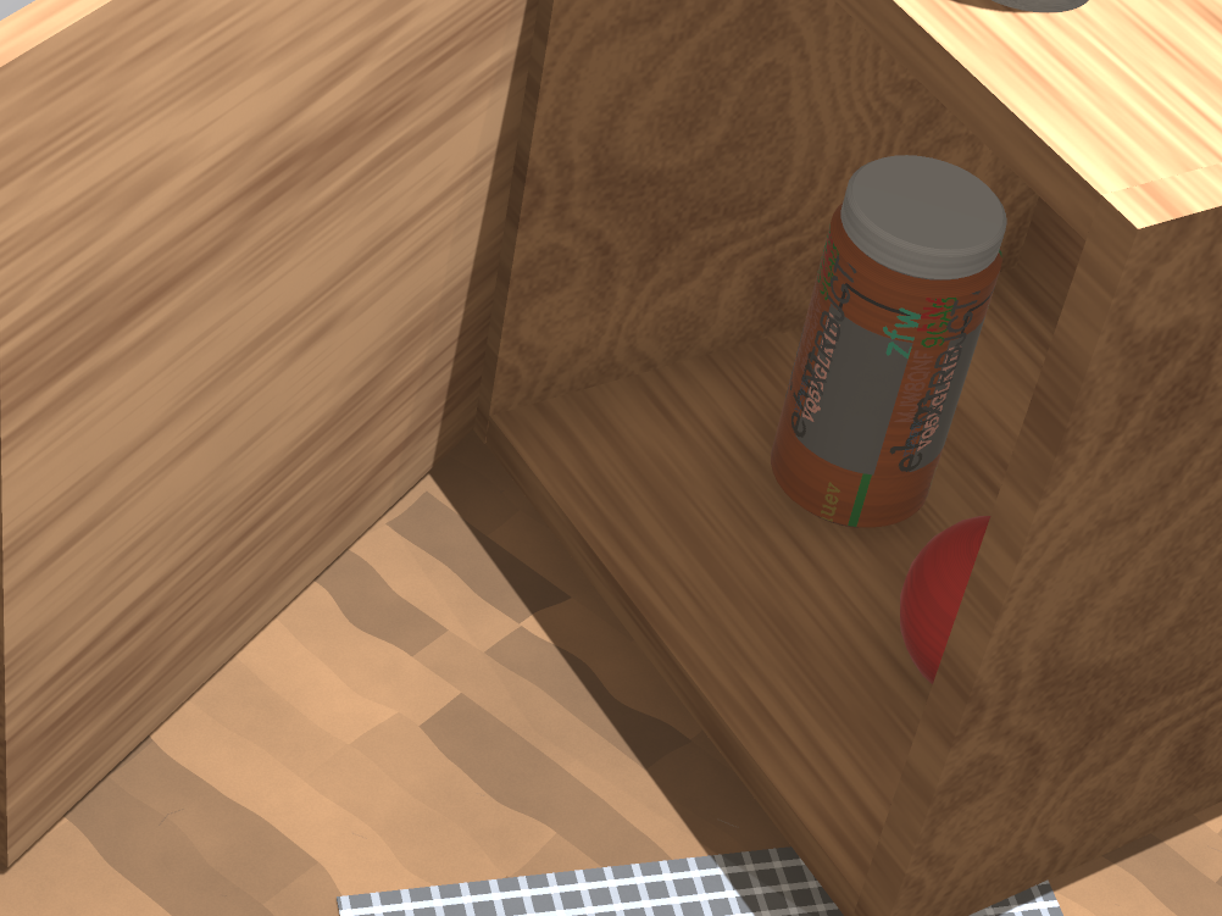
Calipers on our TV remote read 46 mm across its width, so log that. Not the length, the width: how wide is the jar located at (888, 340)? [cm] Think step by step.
Distance from the camera ~ 99.5 cm
Endpoints: (807, 318), (968, 365)
Size in pixels = sqrt((968 - 807)**2 + (365 - 318)**2) = 168 px
Focal length ~ 2490 px
Real size = distance from the camera * size in pixels / focal length = 99.5 * 168 / 2490 = 6.7 cm
